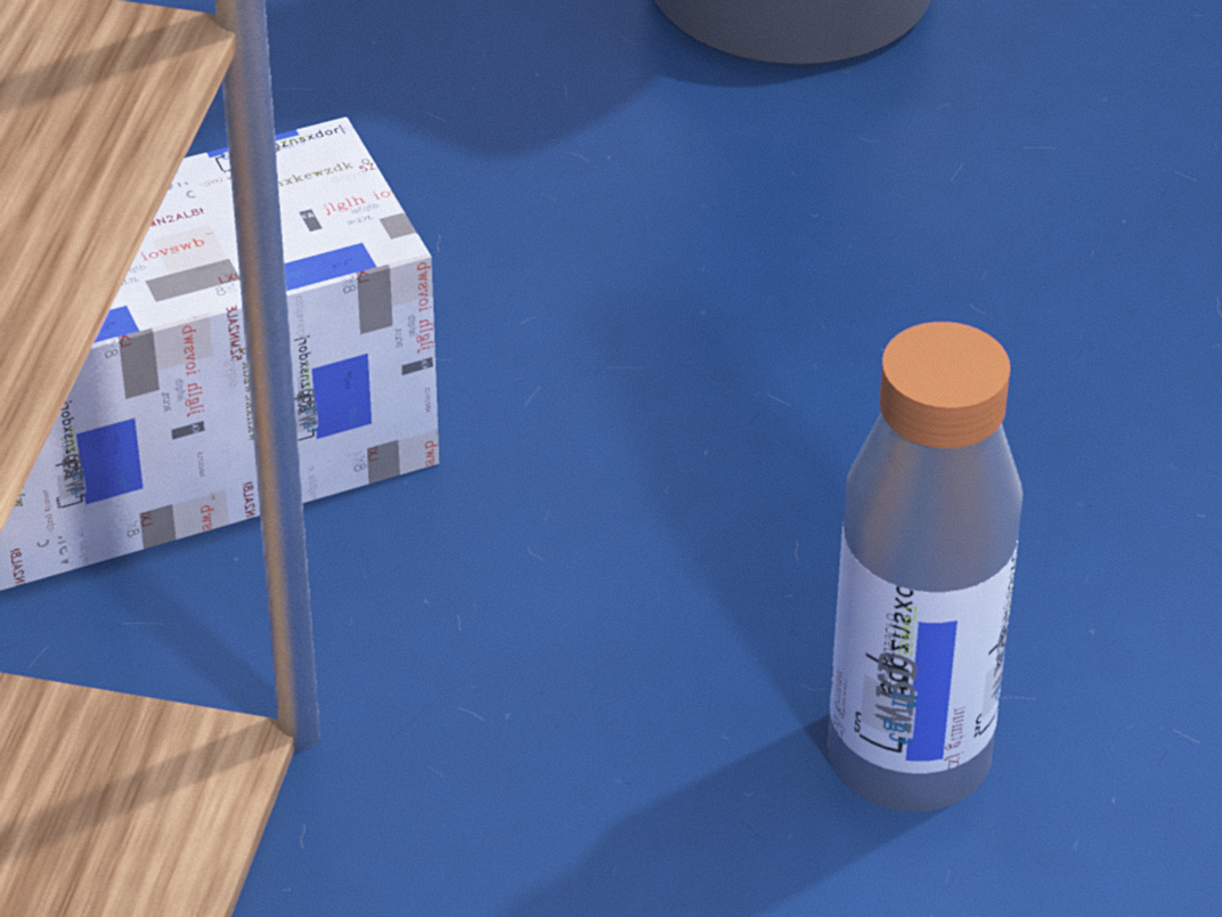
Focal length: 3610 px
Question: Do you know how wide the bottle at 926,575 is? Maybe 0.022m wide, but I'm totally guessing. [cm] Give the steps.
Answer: Distance ≈ 88.0 cm
Opposite edges: (840, 557), (1012, 576)
Apparent span = √((1012 − 840)² + (576 − 557)²) = 173 px
Physical span = distance × apparent span ÷ focal length = 88.0 × 173 ÷ 3610 = 4.2 cm
